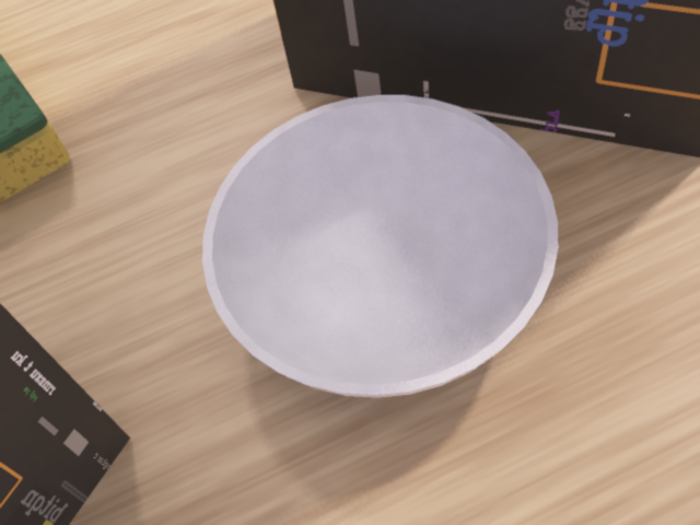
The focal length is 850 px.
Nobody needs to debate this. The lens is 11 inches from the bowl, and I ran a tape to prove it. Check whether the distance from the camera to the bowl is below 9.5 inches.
No.
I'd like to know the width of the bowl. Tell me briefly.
4.1 inches
